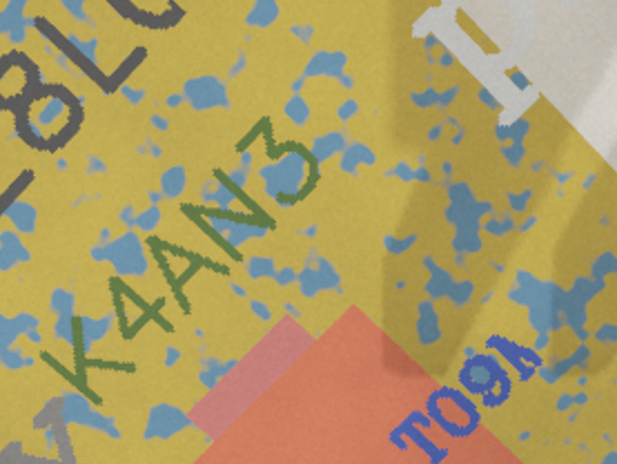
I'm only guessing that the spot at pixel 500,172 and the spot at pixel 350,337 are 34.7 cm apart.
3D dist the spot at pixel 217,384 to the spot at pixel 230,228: 2.4 cm
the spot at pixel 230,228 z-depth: 11.9 cm
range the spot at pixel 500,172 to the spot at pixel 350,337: 3.3 cm
